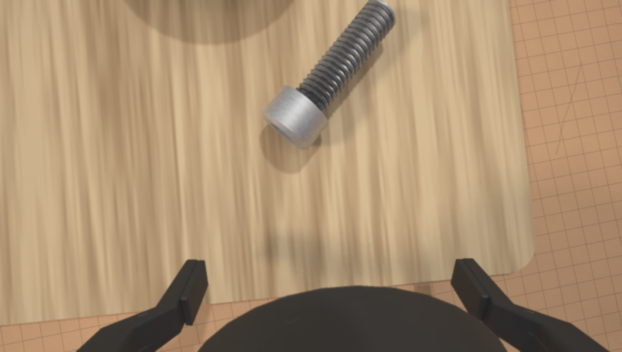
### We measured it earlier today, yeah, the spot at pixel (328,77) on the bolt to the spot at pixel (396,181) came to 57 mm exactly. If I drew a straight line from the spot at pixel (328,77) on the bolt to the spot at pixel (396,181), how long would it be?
57 mm

